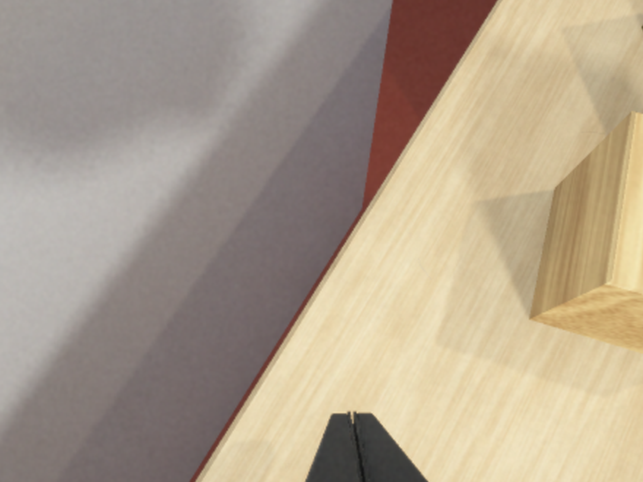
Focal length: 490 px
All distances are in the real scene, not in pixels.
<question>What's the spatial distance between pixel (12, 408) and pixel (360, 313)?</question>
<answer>About 259 mm</answer>
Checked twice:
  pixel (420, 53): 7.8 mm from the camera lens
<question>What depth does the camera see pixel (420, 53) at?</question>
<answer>It looks closer to 1293 mm, so I'd double-check that 7.8 mm.</answer>
